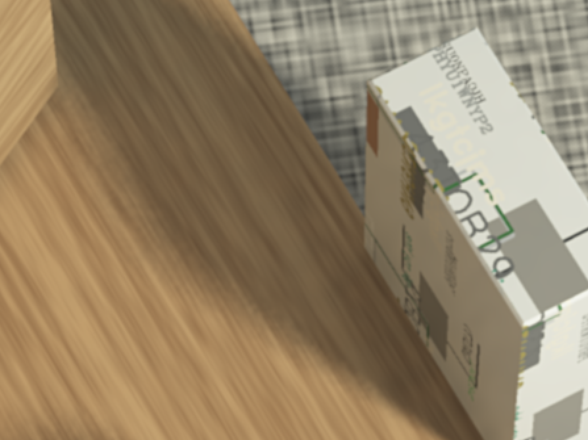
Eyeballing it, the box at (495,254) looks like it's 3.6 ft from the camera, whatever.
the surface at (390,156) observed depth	4.1 ft
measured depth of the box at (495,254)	4 ft
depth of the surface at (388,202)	4.1 ft
